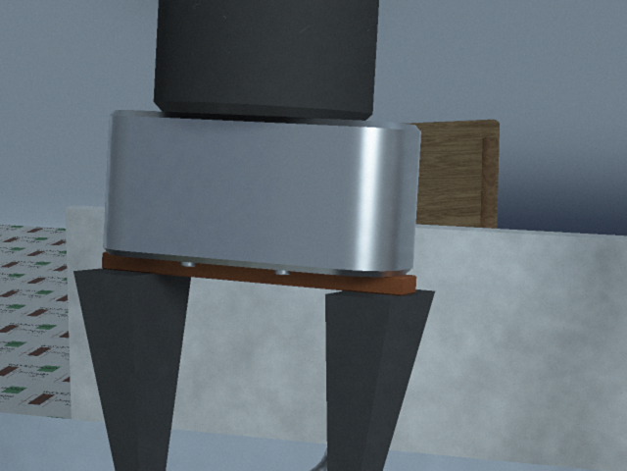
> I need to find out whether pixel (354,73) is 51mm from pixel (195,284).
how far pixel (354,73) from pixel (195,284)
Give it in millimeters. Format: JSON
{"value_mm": 1206}
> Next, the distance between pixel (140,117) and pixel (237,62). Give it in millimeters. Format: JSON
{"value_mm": 47}
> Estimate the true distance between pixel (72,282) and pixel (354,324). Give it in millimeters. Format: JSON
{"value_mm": 1277}
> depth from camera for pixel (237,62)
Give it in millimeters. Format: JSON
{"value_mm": 467}
